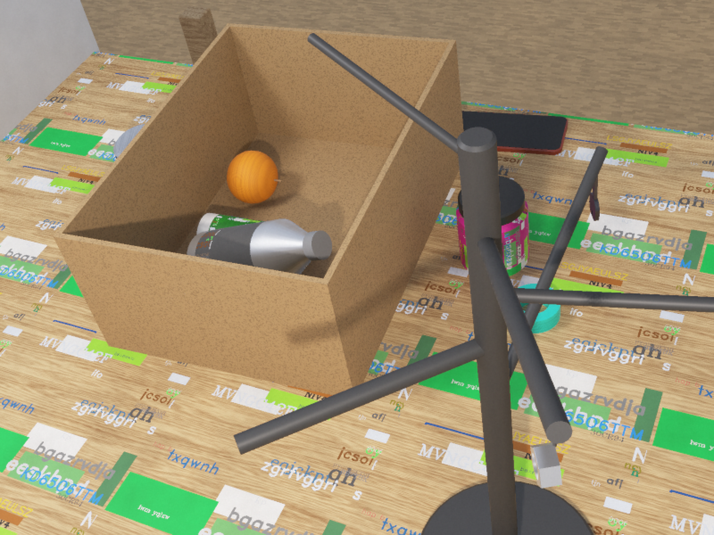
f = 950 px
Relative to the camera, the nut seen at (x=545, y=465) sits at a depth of 37.1 centimetres.
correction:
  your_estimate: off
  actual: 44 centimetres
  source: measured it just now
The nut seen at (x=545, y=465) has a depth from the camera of 44 centimetres.
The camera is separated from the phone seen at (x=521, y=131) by 144.9 centimetres.
